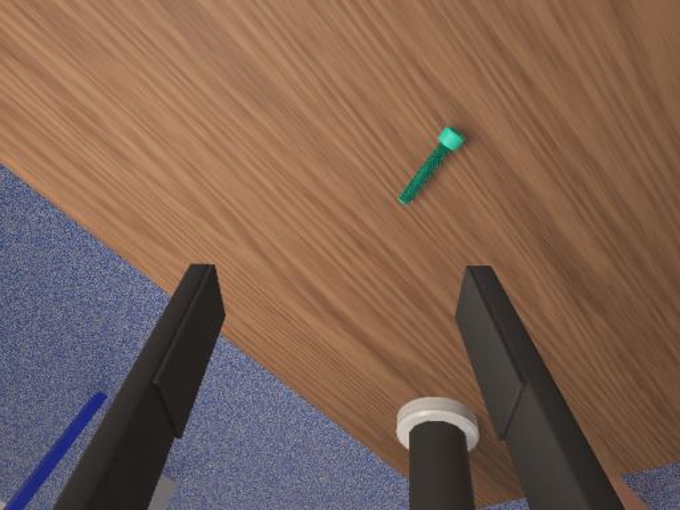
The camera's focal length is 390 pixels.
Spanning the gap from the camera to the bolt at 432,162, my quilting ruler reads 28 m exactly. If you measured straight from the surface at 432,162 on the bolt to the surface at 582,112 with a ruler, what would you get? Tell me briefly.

~10 cm

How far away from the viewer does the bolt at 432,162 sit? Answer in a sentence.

Roughly 28 cm. The 28 m figure must have the wrong number or unit.

